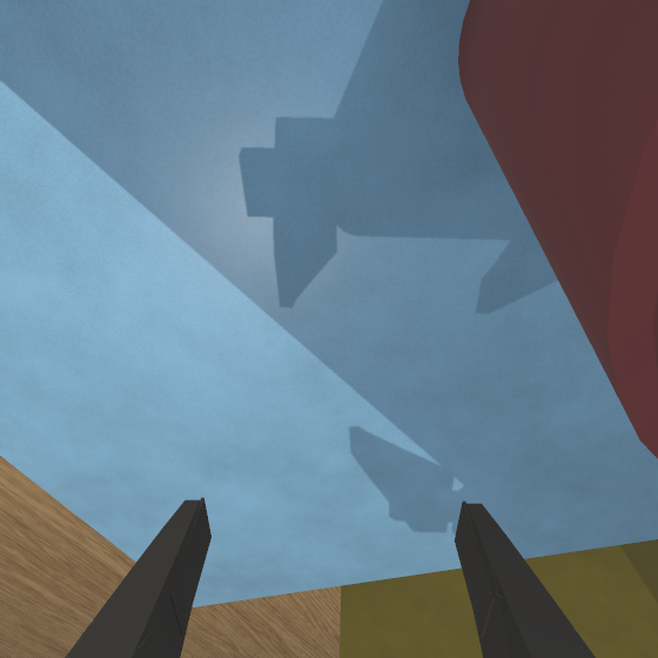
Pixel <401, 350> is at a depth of 17 centimeters.
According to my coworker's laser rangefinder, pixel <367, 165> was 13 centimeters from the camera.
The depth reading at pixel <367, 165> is 13 centimeters.
